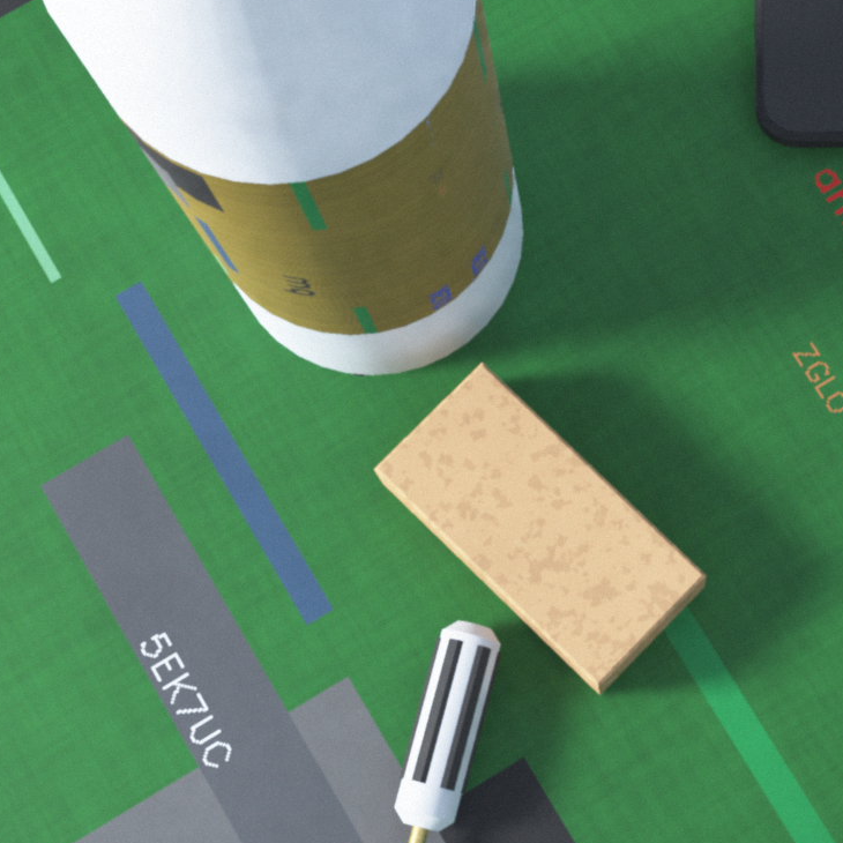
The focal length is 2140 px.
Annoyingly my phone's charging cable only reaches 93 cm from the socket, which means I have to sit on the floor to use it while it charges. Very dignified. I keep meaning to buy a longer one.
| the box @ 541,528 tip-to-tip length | 7.7 cm |
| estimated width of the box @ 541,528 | 3.8 cm |
